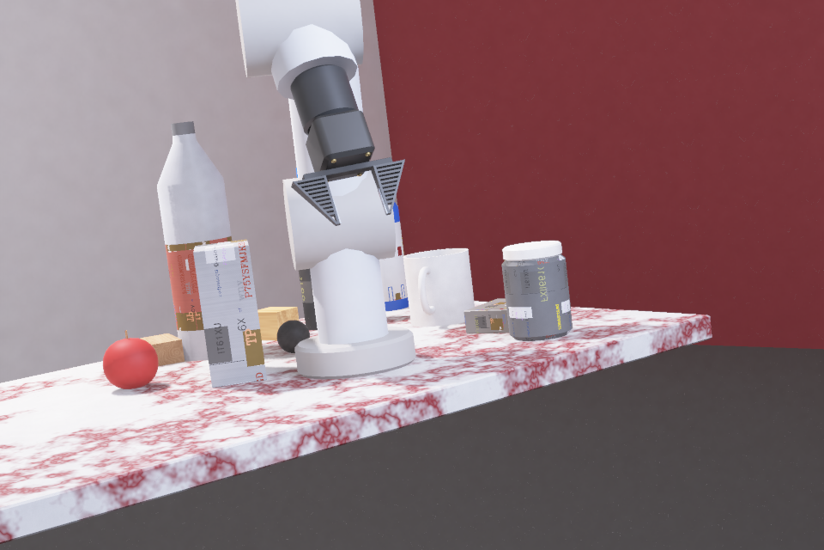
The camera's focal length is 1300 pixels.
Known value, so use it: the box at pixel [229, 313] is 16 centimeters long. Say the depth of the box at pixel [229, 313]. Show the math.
Real size ≈ 16.0 cm (given)
Edges: (220, 242), (239, 383)
Size in the image = sqrt((239 - 220)^2 + (383 - 242)^2) = 142 px
Distance from the camera = focal length * real size / size in the image = 1300 * 16.0 / 142 = 146.5 cm
